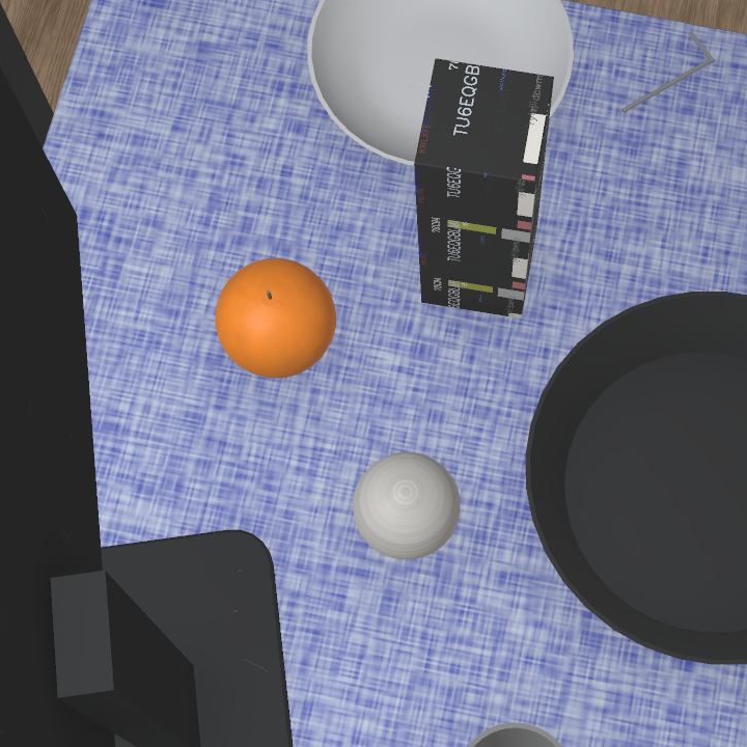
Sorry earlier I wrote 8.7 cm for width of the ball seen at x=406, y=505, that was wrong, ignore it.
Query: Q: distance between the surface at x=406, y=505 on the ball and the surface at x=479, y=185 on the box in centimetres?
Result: 20.2 cm
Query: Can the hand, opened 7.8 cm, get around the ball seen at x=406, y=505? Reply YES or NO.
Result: YES
